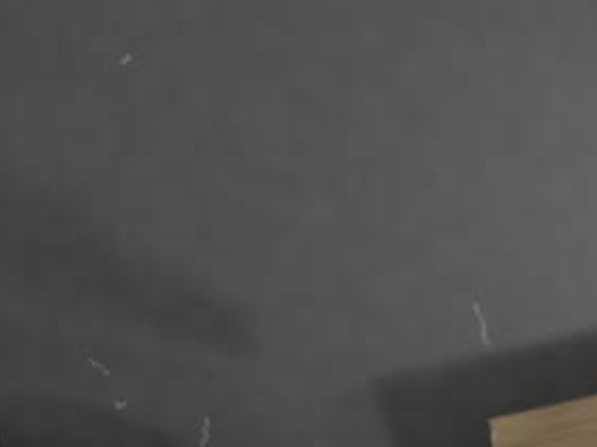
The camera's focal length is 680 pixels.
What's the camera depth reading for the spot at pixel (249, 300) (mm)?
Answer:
144 mm or so.
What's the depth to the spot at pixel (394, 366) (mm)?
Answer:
I'd say 146 mm.
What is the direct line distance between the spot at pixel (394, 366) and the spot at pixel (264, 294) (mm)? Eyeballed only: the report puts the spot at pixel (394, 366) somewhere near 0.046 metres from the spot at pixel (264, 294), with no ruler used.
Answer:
~33 mm
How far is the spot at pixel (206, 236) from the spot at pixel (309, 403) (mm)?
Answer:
Roughly 45 mm.
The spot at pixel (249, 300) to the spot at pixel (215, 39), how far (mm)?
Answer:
Around 54 mm, point to point.
